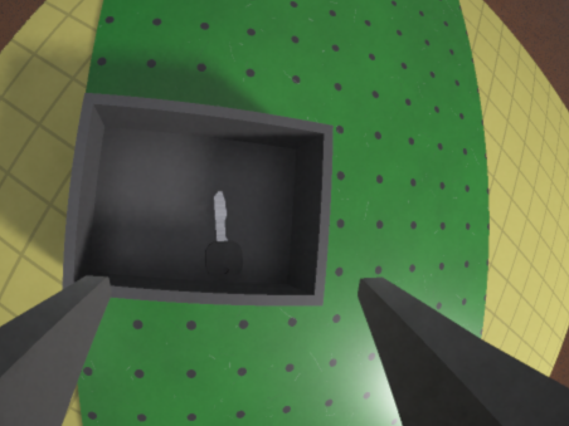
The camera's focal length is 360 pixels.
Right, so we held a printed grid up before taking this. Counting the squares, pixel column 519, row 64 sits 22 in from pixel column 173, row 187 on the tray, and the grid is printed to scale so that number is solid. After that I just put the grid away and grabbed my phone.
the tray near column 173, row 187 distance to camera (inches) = 11
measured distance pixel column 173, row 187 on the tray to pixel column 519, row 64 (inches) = 22
